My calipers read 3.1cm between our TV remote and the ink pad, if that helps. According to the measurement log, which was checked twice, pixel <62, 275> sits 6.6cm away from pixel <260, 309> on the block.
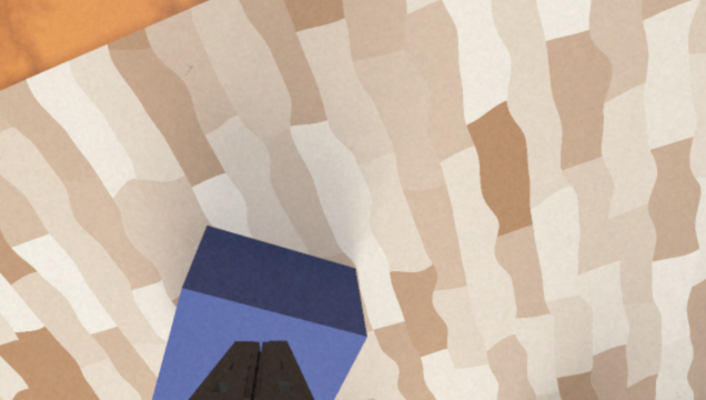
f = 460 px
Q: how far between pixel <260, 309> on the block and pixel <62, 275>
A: 6.6cm
